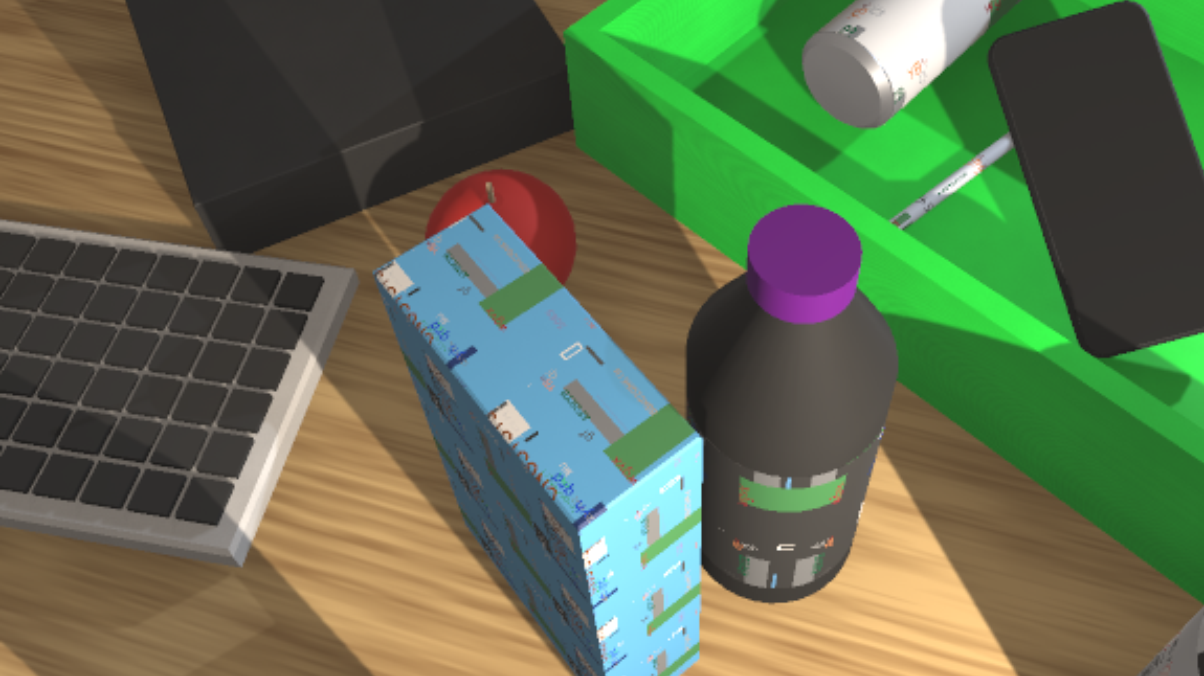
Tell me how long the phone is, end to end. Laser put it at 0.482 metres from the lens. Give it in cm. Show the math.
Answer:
Depth = 48.2 cm, as given
Opposite edges: (1065, 17), (1169, 340)
Span in the image = sqrt((1169 - 1065)^2 + (340 - 17)^2) = 339 px
Focal length: about 1170 px
Physical span = depth * span in the image / focal length = 48.2 * 339 / 1170 = 14.0 cm
